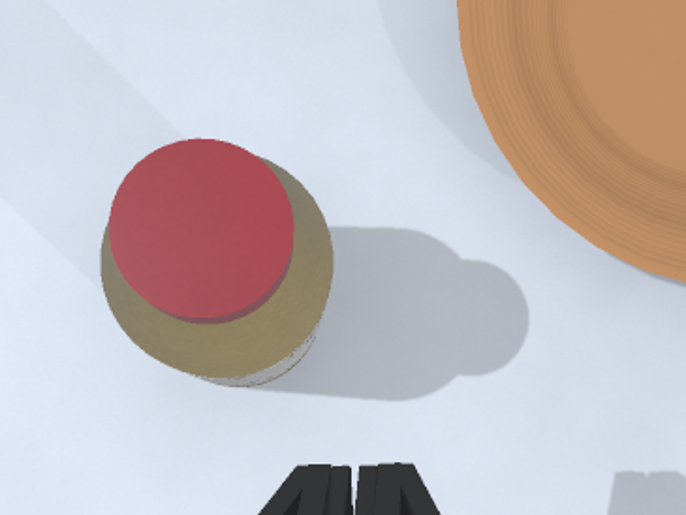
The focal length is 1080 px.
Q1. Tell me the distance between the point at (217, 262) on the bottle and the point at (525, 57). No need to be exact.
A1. 16 centimeters

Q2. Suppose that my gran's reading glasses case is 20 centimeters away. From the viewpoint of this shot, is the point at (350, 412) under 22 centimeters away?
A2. No

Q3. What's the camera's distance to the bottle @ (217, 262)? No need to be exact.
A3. 18 centimeters

